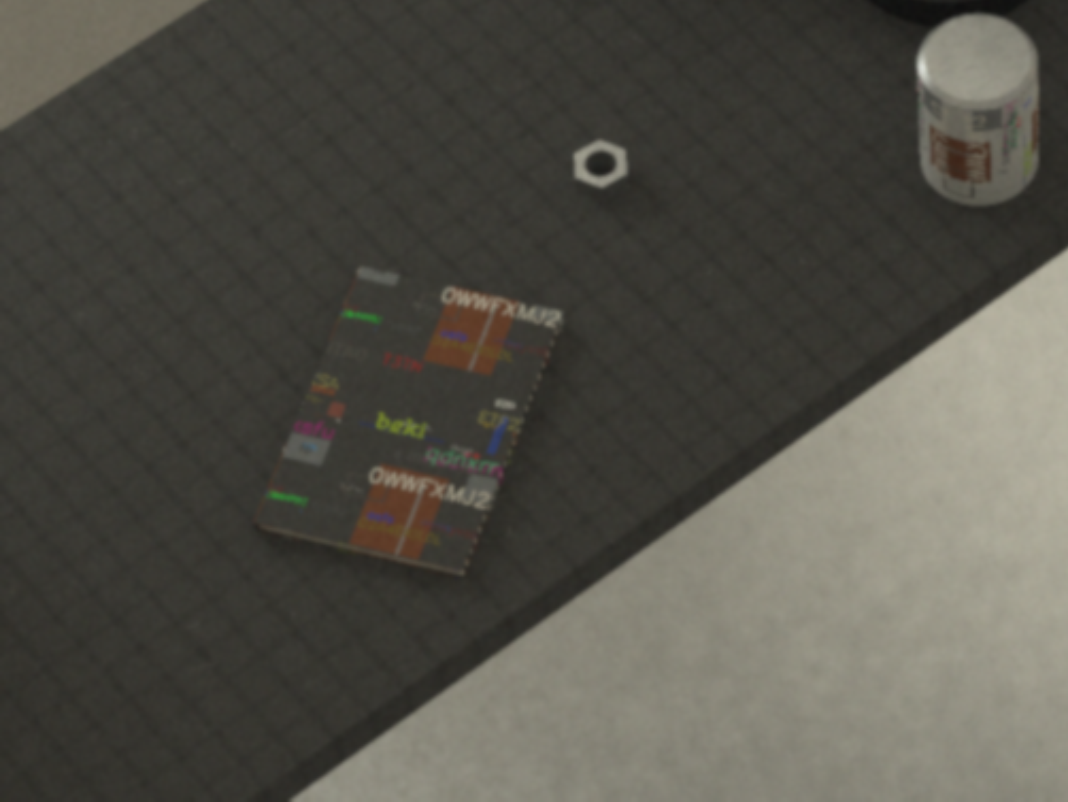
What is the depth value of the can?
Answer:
3.29 metres.
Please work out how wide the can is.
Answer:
0.07 metres.
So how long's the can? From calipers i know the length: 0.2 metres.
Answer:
0.2 metres.
